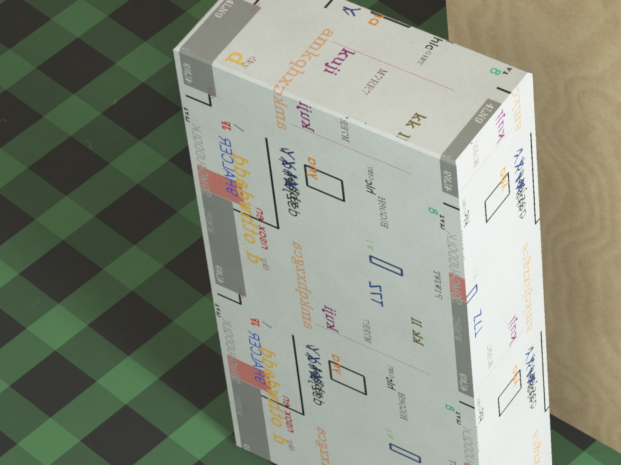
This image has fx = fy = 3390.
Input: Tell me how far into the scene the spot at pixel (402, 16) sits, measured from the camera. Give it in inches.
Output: about 43.8in
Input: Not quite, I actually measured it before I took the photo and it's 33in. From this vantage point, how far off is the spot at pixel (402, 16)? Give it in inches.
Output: 33in
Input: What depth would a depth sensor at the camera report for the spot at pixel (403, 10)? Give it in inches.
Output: about 33.1in
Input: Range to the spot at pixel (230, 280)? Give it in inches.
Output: about 27.8in
